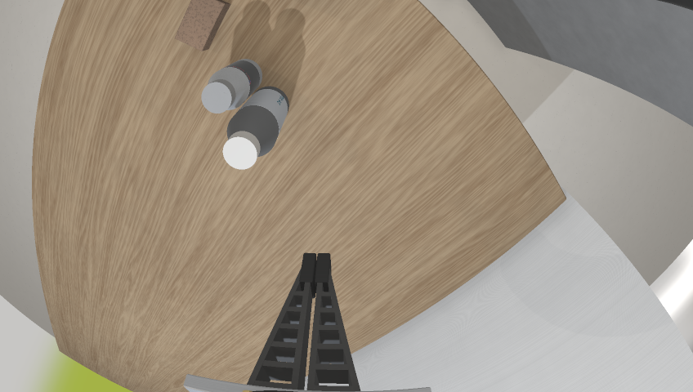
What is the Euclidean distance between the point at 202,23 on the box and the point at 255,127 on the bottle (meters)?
0.156 metres.

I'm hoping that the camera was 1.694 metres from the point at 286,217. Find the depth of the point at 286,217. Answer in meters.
0.447 metres.

